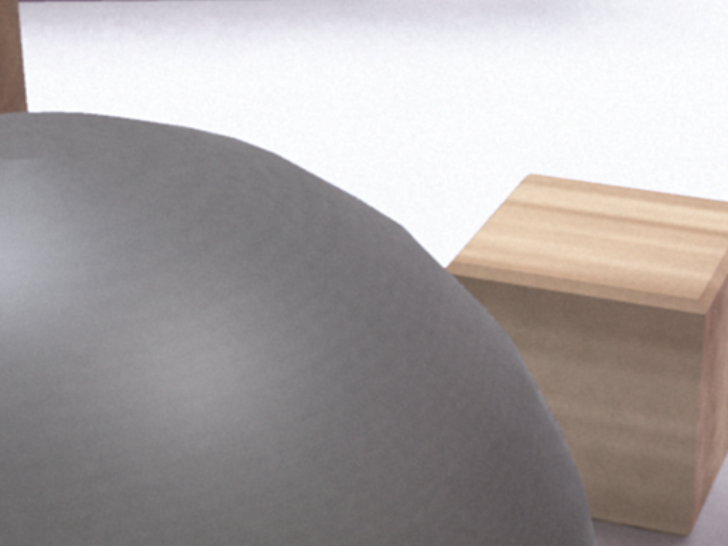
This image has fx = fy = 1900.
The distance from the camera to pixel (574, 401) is 7.4 inches.
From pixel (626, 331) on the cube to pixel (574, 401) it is 0.4 inches.
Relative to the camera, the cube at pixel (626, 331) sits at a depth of 7.2 inches.
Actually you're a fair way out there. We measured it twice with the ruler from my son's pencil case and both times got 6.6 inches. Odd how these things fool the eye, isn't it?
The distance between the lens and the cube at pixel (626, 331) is 6.6 inches.
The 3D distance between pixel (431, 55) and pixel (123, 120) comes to 7.9 inches.
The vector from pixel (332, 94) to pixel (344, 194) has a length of 7.1 inches.
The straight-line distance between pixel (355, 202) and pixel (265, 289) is 0.6 inches.
